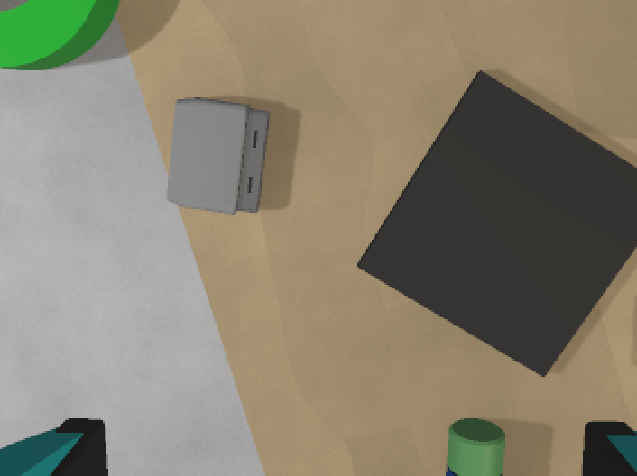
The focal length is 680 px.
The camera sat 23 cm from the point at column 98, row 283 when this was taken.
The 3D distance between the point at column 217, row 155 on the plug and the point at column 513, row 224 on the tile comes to 9.6 cm.
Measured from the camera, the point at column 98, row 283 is 23 cm away.
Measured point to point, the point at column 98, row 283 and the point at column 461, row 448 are 13.2 cm apart.
